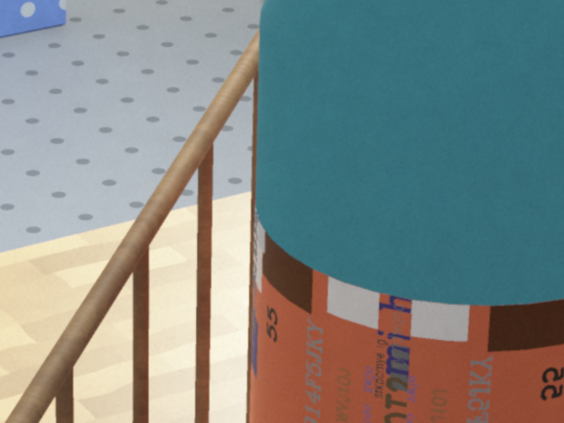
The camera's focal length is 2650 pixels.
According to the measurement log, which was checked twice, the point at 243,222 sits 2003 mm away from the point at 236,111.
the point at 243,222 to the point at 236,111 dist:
2003 mm
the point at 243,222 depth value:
770 mm
